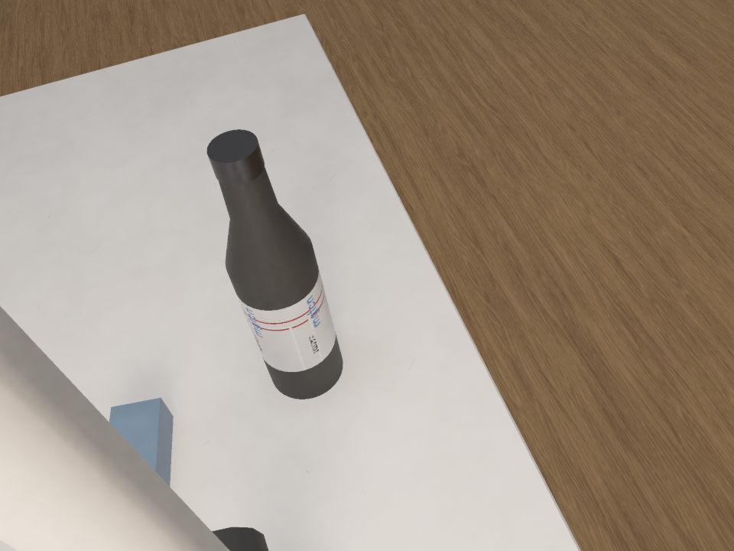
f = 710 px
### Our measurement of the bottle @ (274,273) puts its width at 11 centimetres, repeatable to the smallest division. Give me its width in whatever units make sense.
Based on your figure, 11 centimetres.

